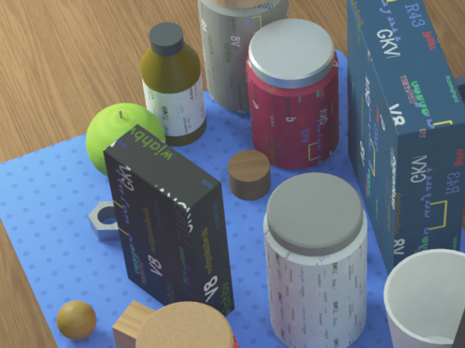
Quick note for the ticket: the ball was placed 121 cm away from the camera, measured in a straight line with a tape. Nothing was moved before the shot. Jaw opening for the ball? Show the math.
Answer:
Depth = 121.0 cm, as given
Opposite edges: (62, 306), (90, 333)
Span in pixels = sqrt((90 - 62)^2 + (333 - 306)^2) = 39 px
Focal length: about 1520 px
Real span = depth * span in pixels / focal length = 121.0 * 39 / 1520 = 3.1 cm
